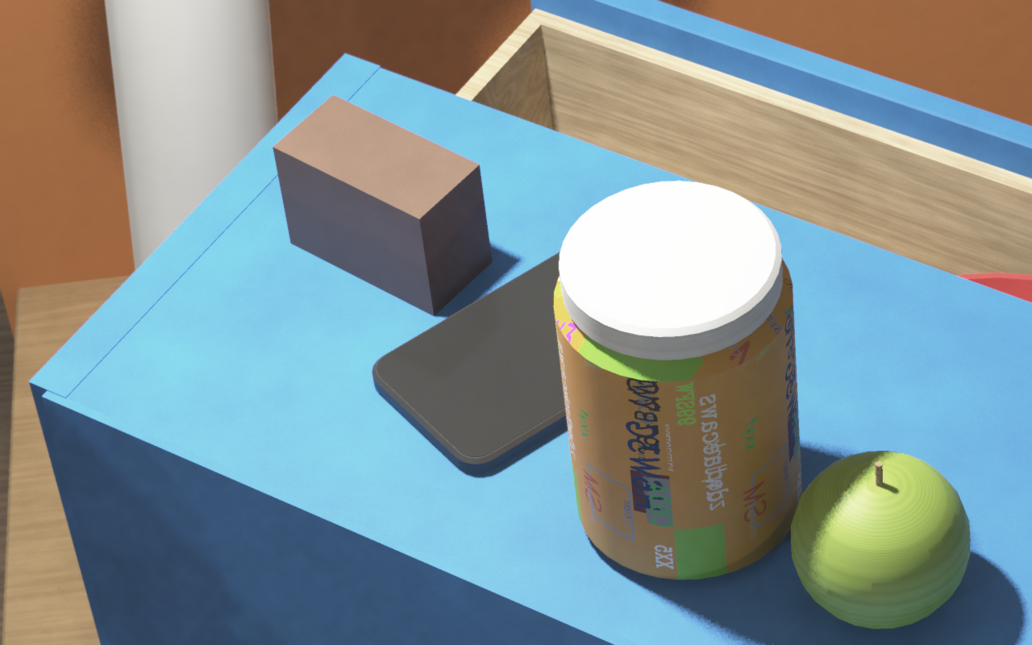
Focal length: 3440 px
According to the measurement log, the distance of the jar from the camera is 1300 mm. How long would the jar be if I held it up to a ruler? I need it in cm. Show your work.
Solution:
Distance from the camera: about 130.0 cm, as given
Edges: (668, 181), (686, 579)
Size in pixels = sqrt((686 - 668)^2 + (579 - 181)^2) = 398 px
Physical size = distance from the camera * size in pixels / focal length = 130.0 * 398 / 3440 = 15.0 cm
